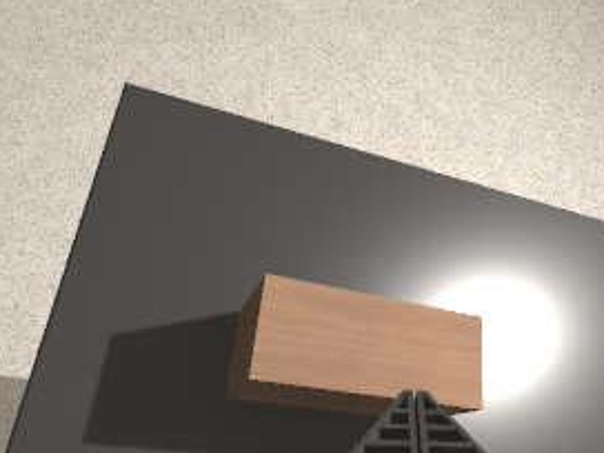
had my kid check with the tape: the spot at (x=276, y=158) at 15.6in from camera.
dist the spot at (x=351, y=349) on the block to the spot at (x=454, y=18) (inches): 59.5
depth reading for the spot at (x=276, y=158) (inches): 15.6
